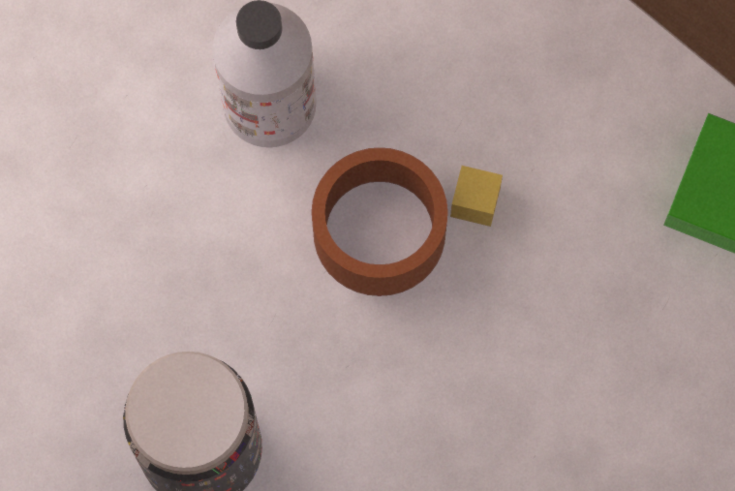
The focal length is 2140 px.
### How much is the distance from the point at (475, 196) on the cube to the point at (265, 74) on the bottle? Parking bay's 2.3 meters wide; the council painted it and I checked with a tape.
~0.18 meters

